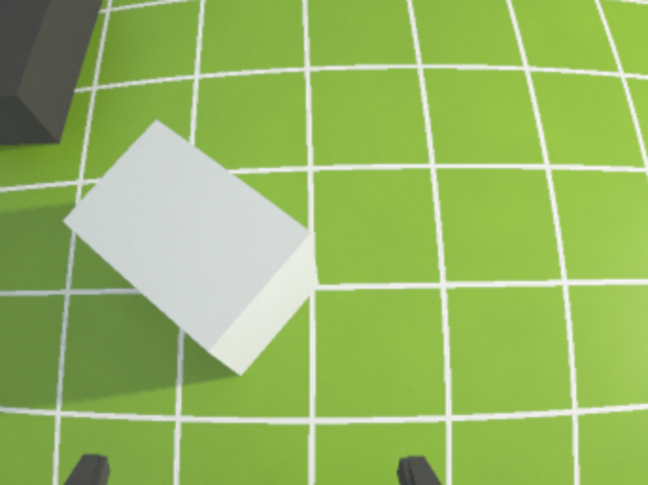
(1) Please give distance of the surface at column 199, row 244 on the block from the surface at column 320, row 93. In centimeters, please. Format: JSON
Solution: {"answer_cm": 12.1}
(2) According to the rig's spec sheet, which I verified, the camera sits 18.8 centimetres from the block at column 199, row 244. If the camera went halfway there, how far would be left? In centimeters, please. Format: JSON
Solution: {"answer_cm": 9.4}
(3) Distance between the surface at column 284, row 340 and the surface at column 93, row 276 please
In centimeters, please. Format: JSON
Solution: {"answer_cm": 9.1}
